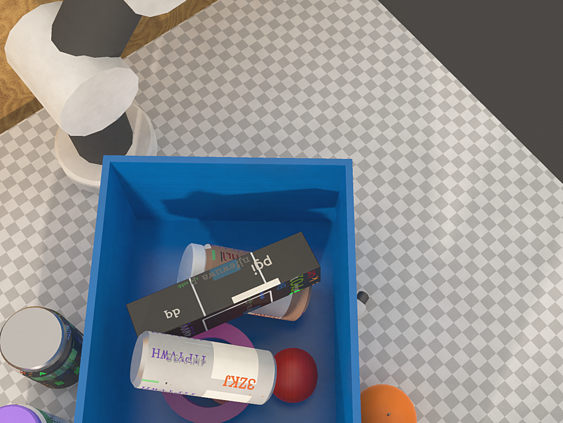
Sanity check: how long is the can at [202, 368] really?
0.138 meters
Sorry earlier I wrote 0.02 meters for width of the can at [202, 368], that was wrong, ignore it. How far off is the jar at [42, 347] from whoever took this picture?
0.718 meters
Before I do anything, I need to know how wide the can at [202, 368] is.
0.052 meters
